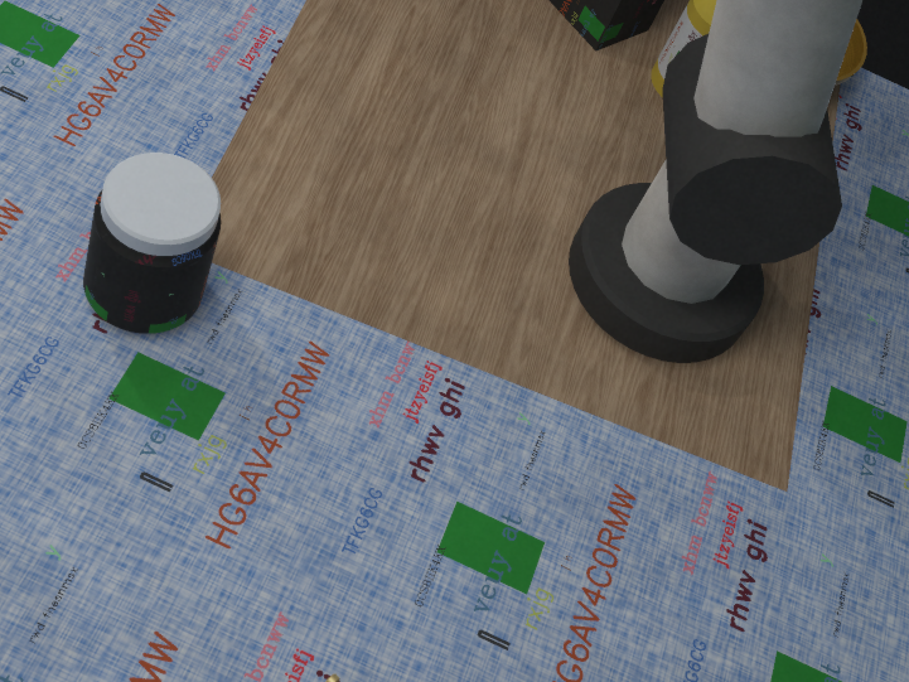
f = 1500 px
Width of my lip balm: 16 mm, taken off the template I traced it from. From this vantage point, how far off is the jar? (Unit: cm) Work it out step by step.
Actual size ~ 7.2 cm
Edges: (91, 228), (213, 258)
Apparent size = sqrt((213 - 91)**2 + (258 - 228)**2) = 126 px
Depth = focal length * actual size / apparent size = 1500 * 7.2 / 126 = 85.7 cm
